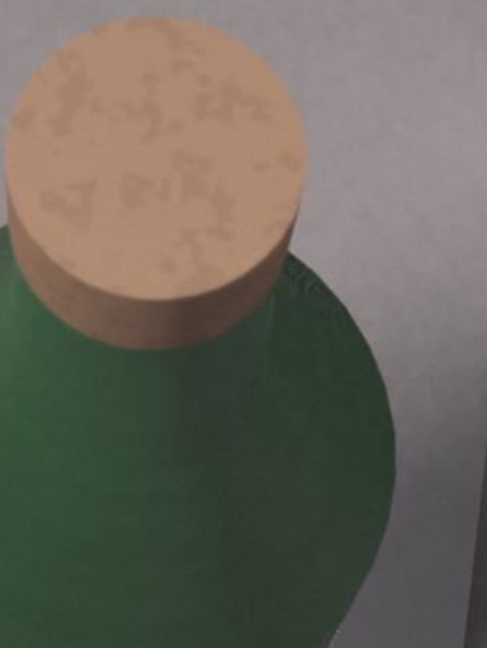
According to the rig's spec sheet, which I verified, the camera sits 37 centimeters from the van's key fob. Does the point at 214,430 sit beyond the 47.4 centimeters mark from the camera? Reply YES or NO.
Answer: NO
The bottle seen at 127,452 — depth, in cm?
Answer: 31
